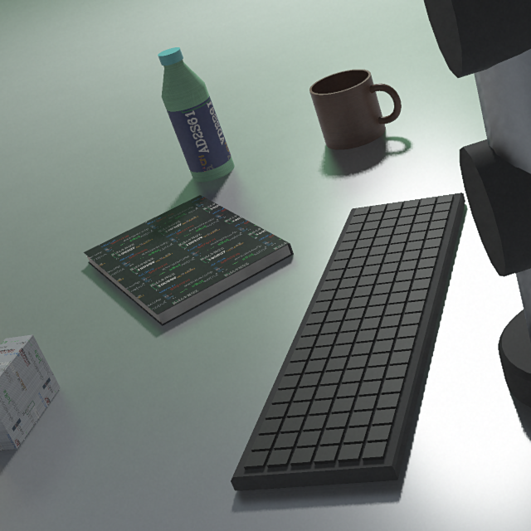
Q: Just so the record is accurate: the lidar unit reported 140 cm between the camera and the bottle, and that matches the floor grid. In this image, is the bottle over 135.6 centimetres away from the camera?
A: Yes
